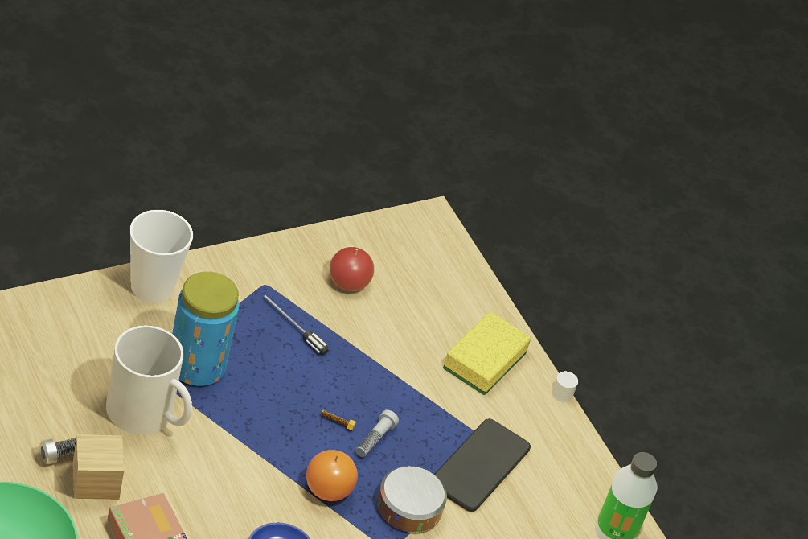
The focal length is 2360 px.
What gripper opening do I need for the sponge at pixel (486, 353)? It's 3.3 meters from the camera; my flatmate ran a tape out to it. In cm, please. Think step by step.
Distance ≈ 330.0 cm (from the question)
Opposite edges: (467, 333), (506, 372)
Apparent size = sqrt((506 - 467)^2 + (372 - 333)^2) = 55 px
Real size = distance * apparent size / focal length = 330.0 * 55 / 2360 = 7.7 cm
